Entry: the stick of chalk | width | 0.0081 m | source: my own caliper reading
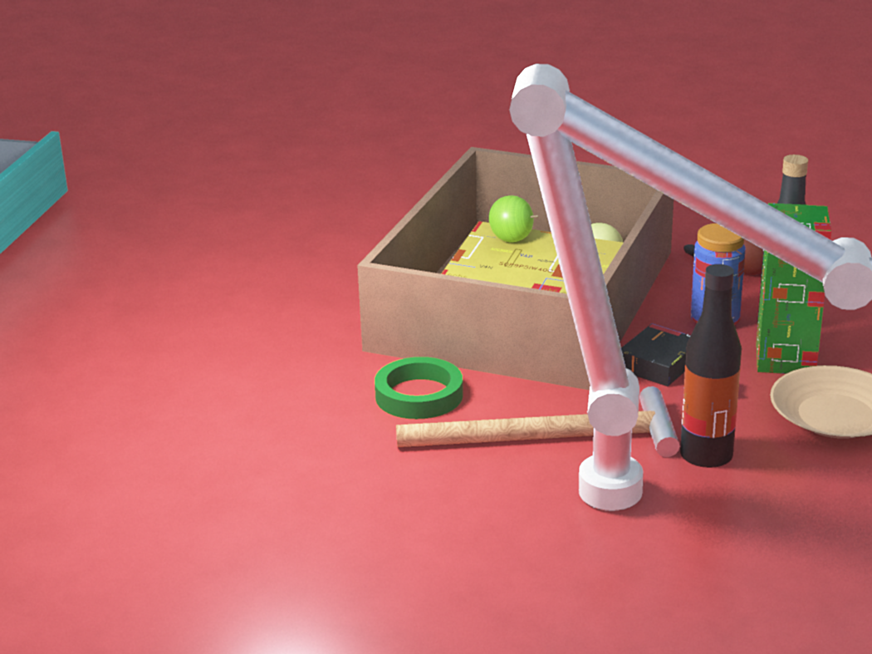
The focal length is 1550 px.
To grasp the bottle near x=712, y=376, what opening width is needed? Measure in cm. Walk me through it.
Distance from the camera ≈ 167.4 cm
Opposite edges: (685, 363), (740, 367)
Apparent size = √((740 - 685)² + (367 - 363)²) = 55 px
Real size = distance from the camera · apparent size / focal length = 167.4 · 55 / 1550 = 5.9 cm
